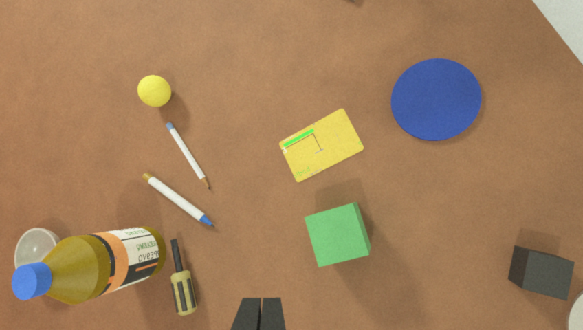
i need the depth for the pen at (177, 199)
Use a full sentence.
The z-distance from the camera to the pen at (177, 199) is 40.4 cm.
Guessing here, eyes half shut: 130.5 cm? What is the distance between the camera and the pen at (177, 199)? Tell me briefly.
The scene depth at the pen at (177, 199) is 40.4 cm.
